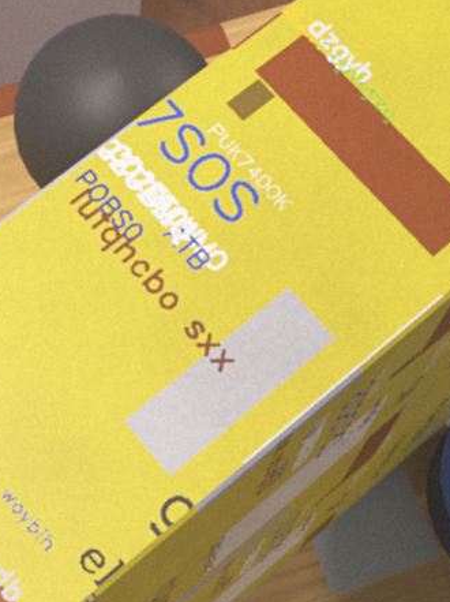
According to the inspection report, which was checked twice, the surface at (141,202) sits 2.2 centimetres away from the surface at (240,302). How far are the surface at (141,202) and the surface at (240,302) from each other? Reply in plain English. The straight-line distance between the surface at (141,202) and the surface at (240,302) is 2.2 centimetres.
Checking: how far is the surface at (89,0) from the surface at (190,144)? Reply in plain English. Between the surface at (89,0) and the surface at (190,144), the distance is 89.2 centimetres.
